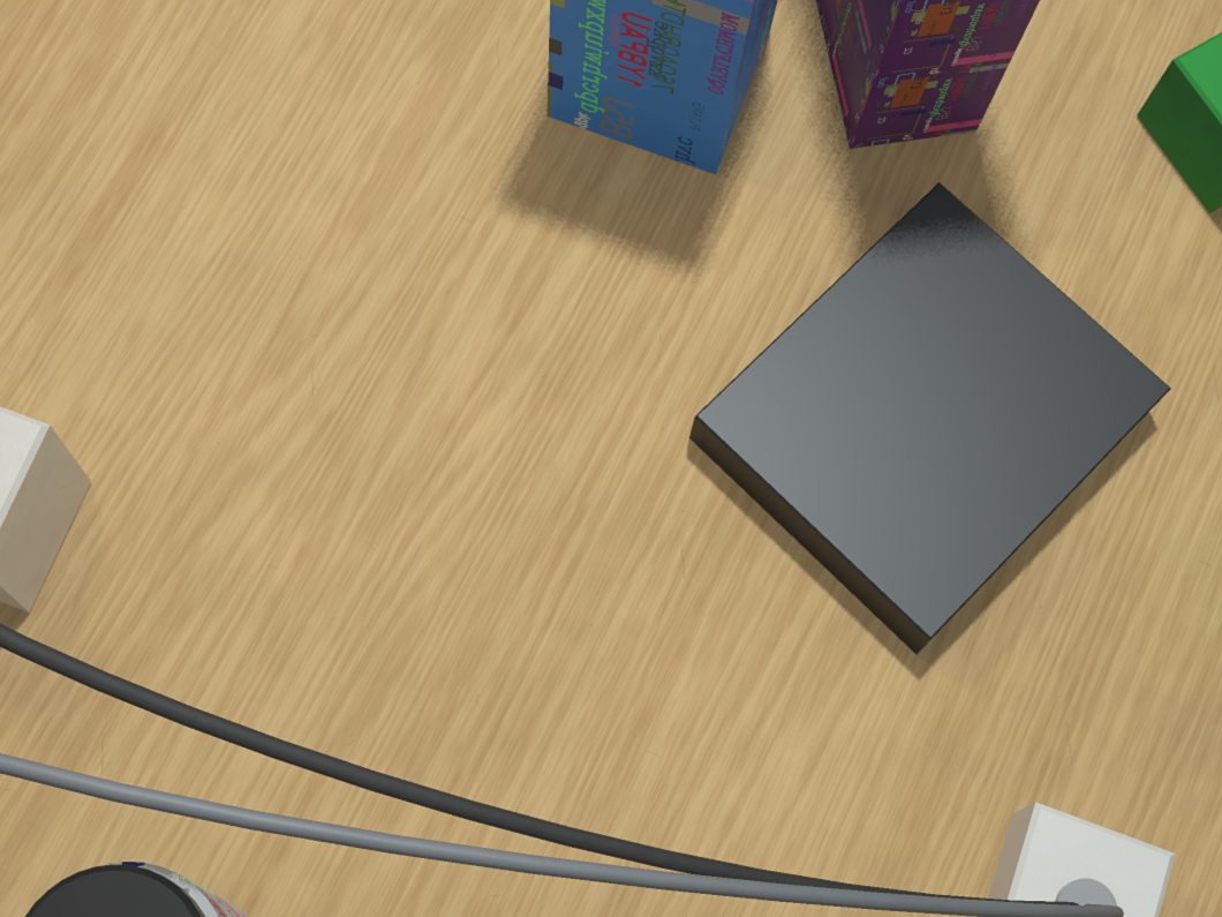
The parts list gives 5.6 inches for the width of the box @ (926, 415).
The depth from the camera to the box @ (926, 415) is 29.8 inches.
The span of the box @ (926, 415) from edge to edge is 5.6 inches.
